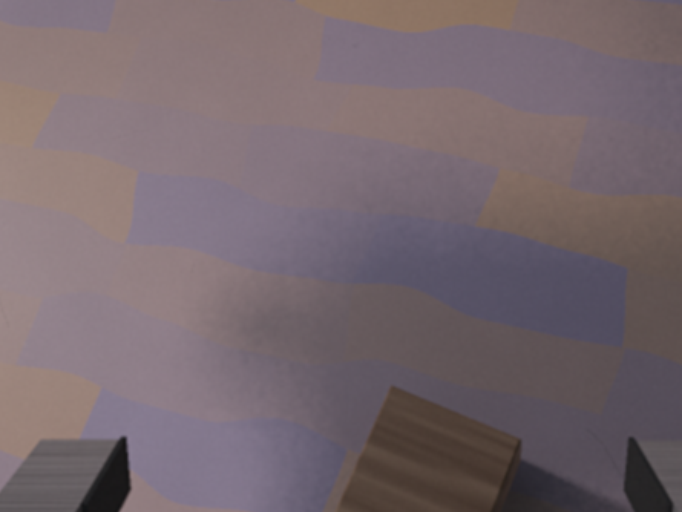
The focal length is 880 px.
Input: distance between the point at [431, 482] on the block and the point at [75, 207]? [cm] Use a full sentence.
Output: The straight-line distance between the point at [431, 482] on the block and the point at [75, 207] is 13.8 cm.
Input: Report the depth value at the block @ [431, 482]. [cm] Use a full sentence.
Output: In camera coordinates, the block @ [431, 482] has a depth of 18.4 cm.
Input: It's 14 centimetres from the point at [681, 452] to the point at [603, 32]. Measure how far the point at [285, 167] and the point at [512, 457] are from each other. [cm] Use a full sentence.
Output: Measured in 3D, the distance from the point at [285, 167] to the point at [512, 457] is 10.6 cm.
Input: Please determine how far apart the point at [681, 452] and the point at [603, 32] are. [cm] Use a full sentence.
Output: Measured point to point, the point at [681, 452] and the point at [603, 32] are 14 cm apart.
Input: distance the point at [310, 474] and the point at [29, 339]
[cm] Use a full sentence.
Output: Taking depth into account, the point at [310, 474] and the point at [29, 339] are 8.6 cm apart.
